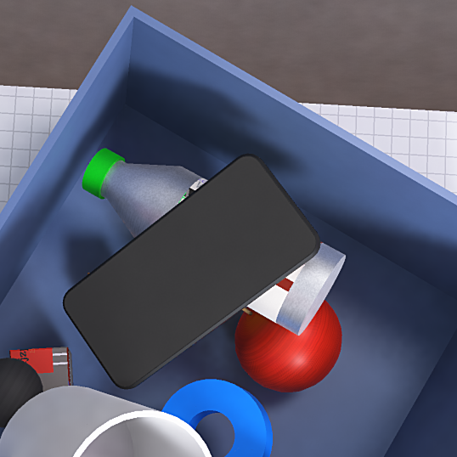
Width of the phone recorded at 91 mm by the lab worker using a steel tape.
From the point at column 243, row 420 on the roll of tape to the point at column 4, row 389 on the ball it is 197 mm.
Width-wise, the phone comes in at 91 mm.
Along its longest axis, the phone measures 189 mm.
